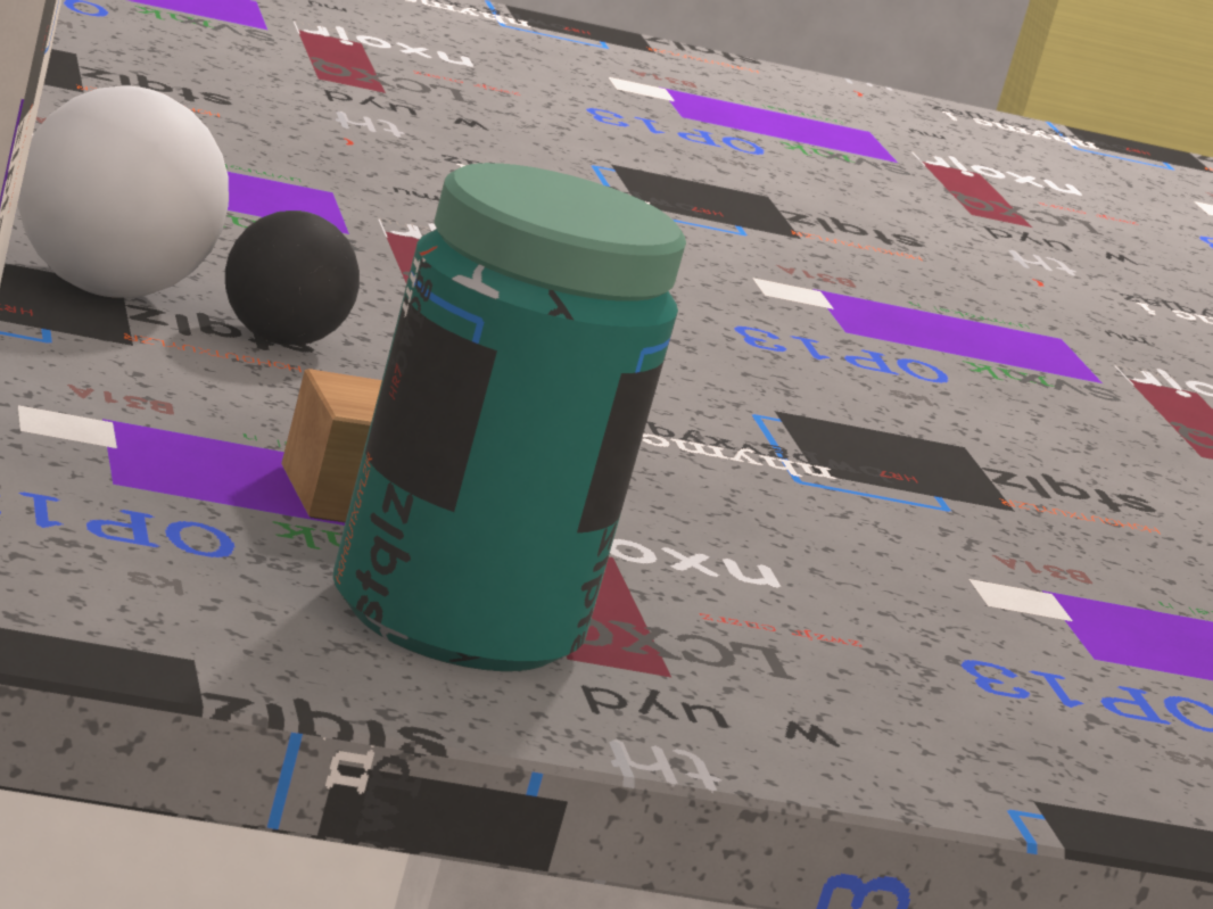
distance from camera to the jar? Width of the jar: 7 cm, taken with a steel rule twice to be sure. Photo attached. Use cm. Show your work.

Actual size = 7.0 cm (from the question)
Edge pixels: (382, 383), (636, 455)
Size in pixels = sqrt((636 - 382)**2 + (455 - 383)**2) = 264 px
Focal length ~ 3560 px
Depth = focal length * actual size / size in pixels = 3560 * 7.0 / 264 = 94.4 cm
